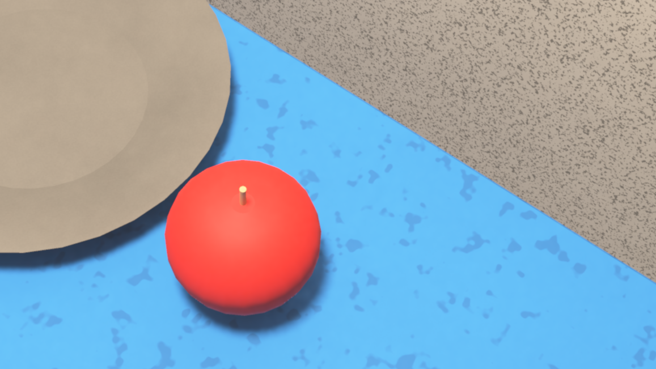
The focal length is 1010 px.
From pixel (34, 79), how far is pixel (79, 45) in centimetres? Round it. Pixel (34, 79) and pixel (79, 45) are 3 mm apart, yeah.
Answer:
Roughly 3cm. The 3 mm figure must have the wrong number or unit.
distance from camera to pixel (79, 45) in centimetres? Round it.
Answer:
47cm from the camera.
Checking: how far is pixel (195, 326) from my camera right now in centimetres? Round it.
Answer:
About 41cm.
